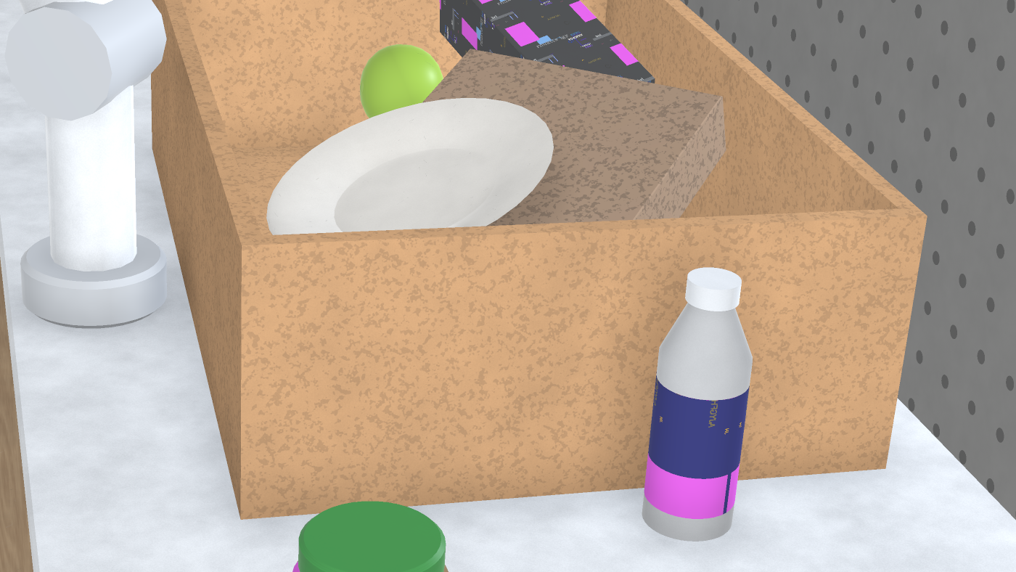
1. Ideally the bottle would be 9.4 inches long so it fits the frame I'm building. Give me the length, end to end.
6.3 inches
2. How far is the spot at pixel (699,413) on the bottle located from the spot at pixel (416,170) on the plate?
10.7 inches
